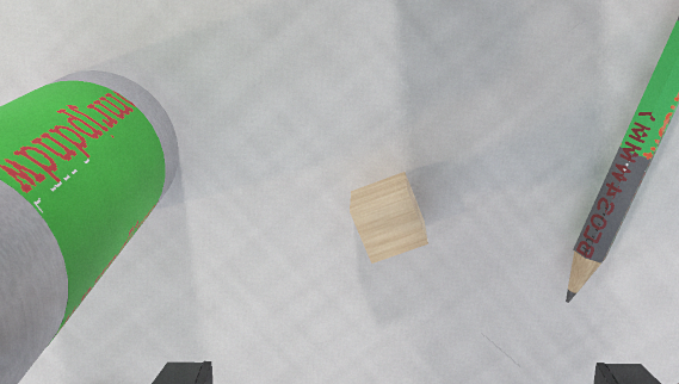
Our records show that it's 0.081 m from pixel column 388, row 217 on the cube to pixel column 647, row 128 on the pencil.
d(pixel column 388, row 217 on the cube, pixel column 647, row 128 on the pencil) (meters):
0.081
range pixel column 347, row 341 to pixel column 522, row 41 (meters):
0.116
